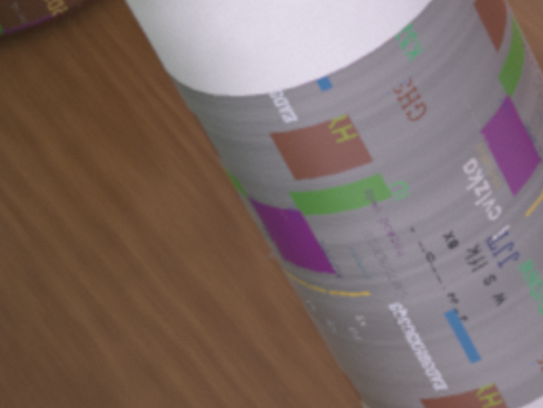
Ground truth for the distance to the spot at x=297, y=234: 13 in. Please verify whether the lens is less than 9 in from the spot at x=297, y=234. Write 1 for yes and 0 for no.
0
